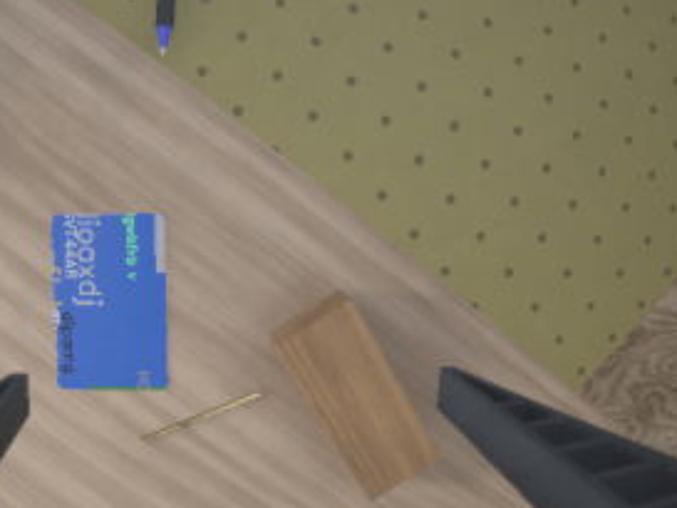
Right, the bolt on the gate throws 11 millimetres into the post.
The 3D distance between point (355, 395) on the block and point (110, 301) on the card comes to 122 millimetres.
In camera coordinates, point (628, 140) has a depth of 347 millimetres.
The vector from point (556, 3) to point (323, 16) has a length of 129 millimetres.
